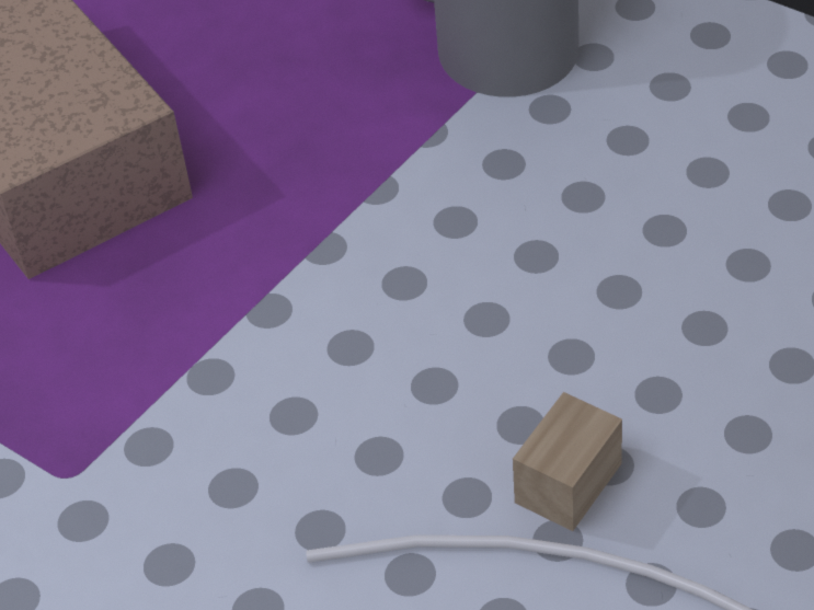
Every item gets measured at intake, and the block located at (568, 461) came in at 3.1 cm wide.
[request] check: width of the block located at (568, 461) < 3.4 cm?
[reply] Yes
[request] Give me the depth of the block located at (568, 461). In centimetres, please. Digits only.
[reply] 64.3
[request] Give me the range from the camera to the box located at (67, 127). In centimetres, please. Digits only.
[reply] 70.5
